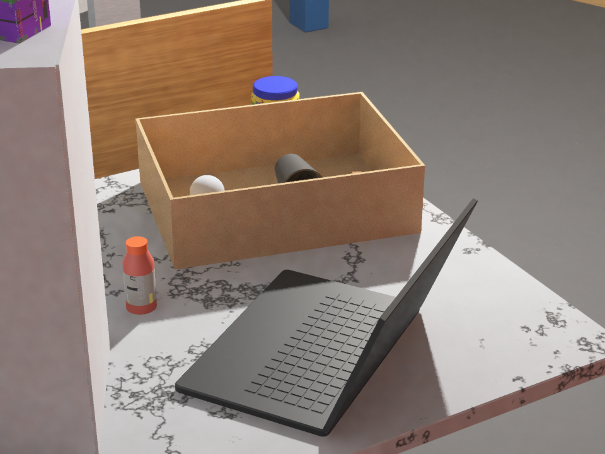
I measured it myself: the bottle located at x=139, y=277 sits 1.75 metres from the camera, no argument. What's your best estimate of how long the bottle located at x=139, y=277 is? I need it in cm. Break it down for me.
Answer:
Depth: about 175.0 cm, as given
Edge pixels: (136, 236), (142, 314)
Size in the image = sqrt((142 - 136)^2 + (314 - 236)^2) = 78 px
Focal length: about 1240 px
Actual size = depth * size in the image / focal length = 175.0 * 78 / 1240 = 11.0 cm
